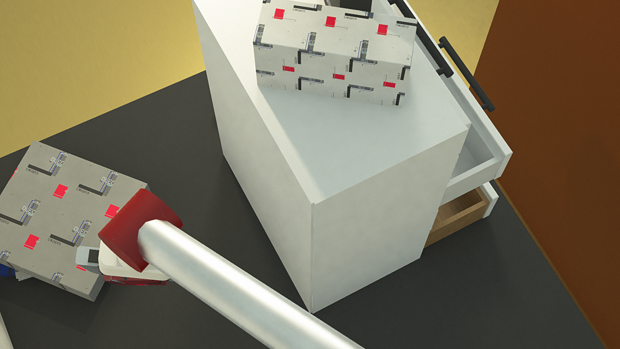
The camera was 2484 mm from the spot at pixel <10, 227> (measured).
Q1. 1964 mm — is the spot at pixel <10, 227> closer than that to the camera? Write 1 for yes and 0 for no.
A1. 0

